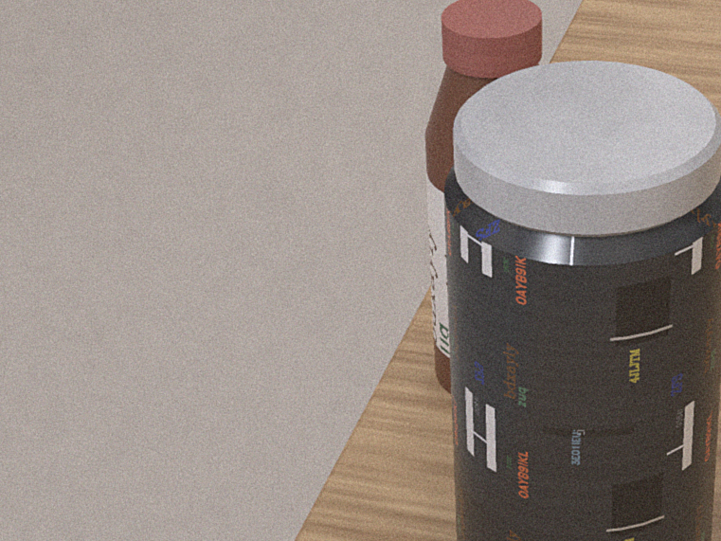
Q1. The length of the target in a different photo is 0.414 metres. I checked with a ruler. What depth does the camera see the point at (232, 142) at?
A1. 2.371 metres

